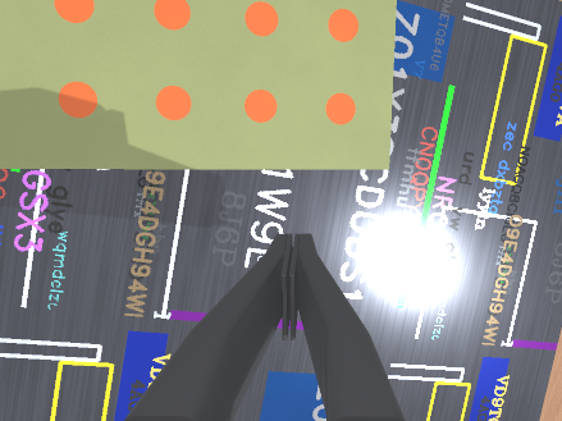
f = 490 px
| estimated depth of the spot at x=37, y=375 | 8 inches. |
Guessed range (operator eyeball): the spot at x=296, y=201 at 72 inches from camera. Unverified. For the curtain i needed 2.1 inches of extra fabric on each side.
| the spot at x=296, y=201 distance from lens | 9 inches. |
